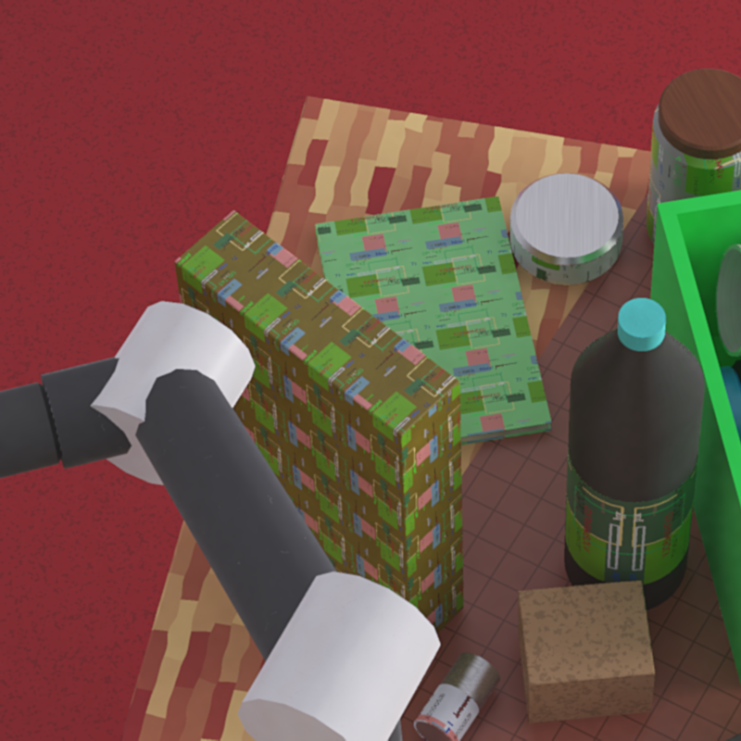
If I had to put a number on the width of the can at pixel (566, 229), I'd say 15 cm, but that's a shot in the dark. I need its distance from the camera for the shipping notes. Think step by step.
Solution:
Actual size ≈ 8.4 cm
Opposite edges: (510, 228), (622, 228)
Size in the image = 622 - 510 = 112 px
Focal length ≈ 3260 px
Distance from the camera = focal length × actual size / size in the image = 3260 × 8.4 / 112 = 244.5 cm
